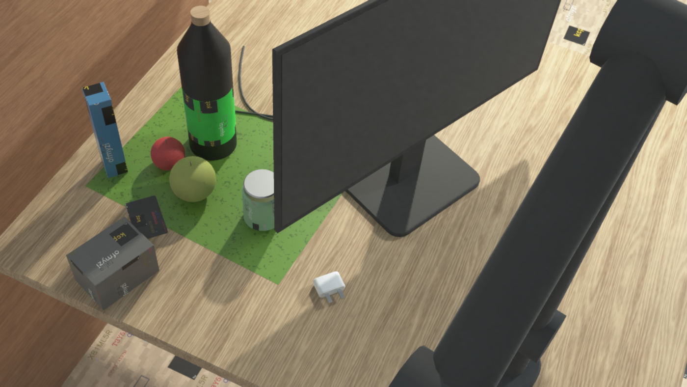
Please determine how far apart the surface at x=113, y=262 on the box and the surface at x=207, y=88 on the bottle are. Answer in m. About 0.32 m apart.
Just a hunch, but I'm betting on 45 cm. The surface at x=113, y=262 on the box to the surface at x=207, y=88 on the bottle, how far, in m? Around 0.32 m, point to point.
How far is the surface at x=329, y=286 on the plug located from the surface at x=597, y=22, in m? approx 2.31 m
